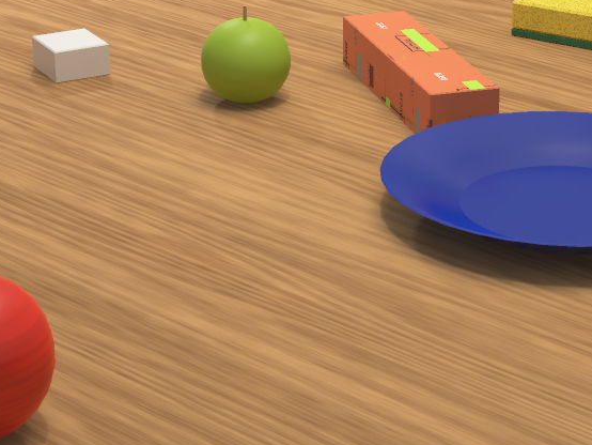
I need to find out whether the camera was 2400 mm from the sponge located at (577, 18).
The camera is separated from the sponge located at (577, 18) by 1382 mm.
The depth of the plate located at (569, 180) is 1126 mm.
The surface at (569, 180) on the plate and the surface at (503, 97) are 171 mm apart.
